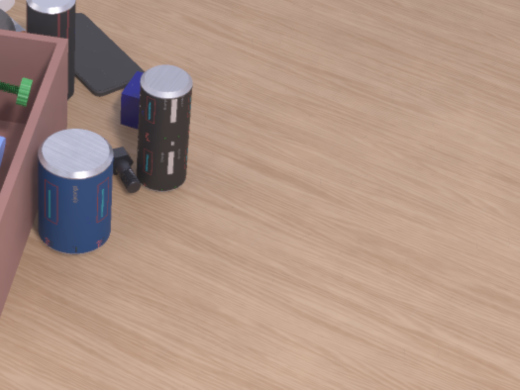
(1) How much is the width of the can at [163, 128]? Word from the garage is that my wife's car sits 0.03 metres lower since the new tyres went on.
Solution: About 0.05 metres across.
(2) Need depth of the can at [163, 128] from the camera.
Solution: Somewhere near 1.81 metres.
